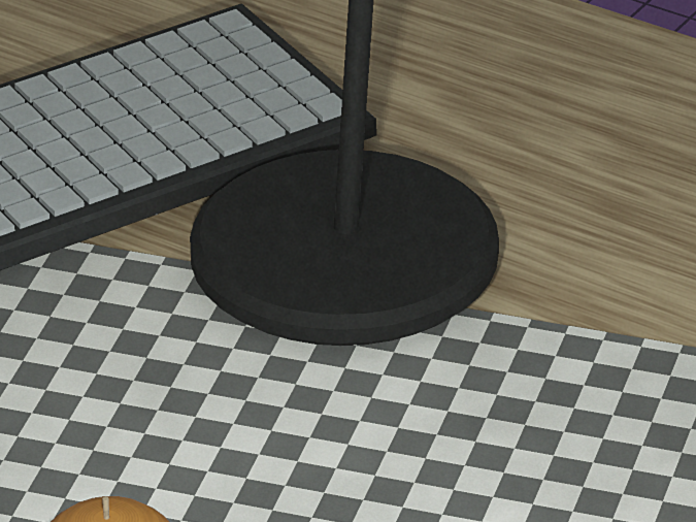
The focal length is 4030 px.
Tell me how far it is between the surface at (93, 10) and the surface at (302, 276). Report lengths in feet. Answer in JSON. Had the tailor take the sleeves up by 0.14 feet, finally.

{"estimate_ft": 1}

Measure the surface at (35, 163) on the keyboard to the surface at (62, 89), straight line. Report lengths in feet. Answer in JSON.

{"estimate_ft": 0.2}

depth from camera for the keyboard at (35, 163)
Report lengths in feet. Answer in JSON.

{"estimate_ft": 6.5}

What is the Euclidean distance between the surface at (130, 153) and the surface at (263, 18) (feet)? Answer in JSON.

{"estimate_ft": 0.5}

